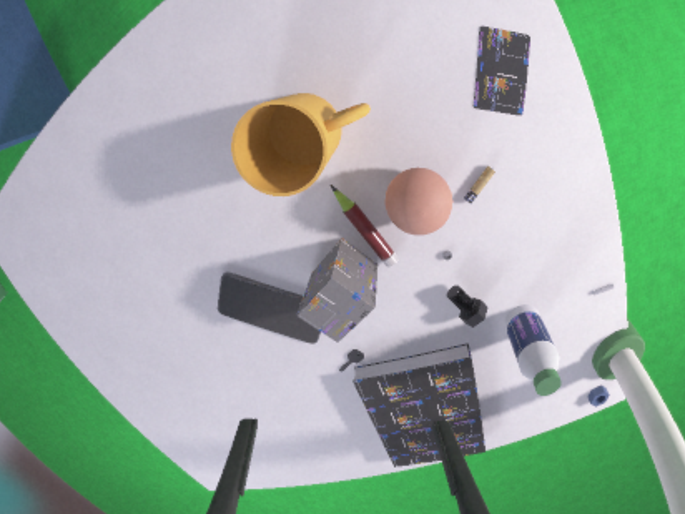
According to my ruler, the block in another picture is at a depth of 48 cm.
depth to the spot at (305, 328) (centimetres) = 48.4
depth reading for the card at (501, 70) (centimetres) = 31.9
